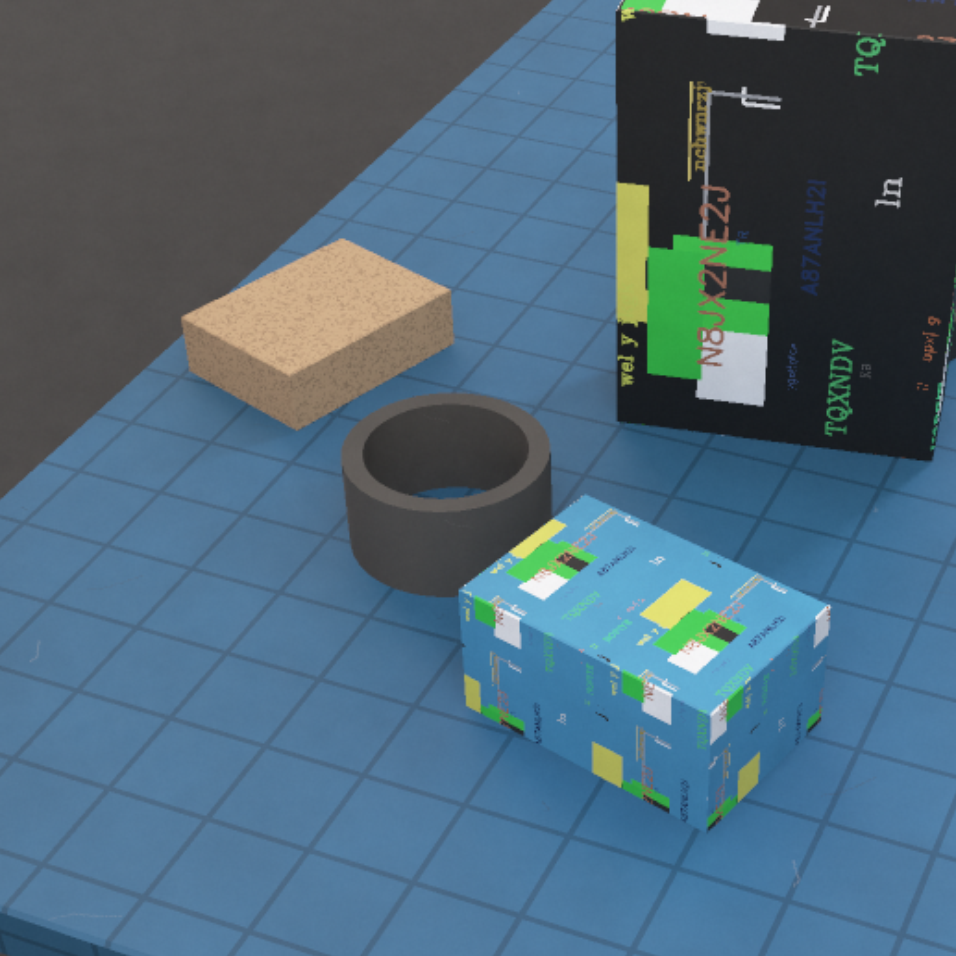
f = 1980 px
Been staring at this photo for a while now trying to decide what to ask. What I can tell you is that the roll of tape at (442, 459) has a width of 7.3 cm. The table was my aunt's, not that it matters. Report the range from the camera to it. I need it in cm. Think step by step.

True span = 7.3 cm, as given
Opposite edges: (346, 503), (549, 486)
Span in pixels = √((549 − 346)² + (503 − 486)²) = 204 px
Depth = focal length × true span ÷ span in pixels = 1980 × 7.3 ÷ 204 = 70.9 cm
